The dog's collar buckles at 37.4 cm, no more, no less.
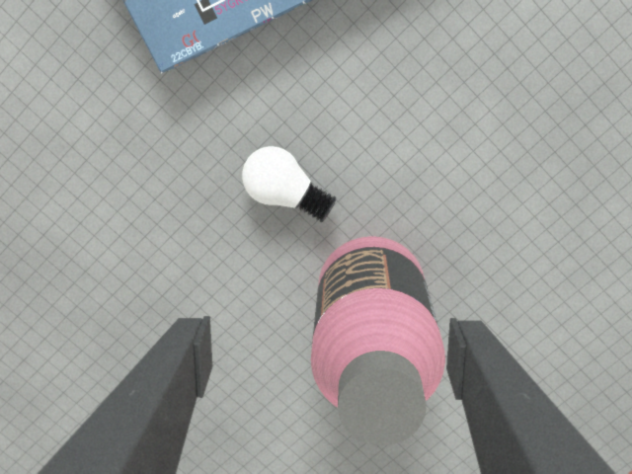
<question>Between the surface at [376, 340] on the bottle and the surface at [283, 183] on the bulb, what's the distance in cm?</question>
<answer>8.7 cm</answer>
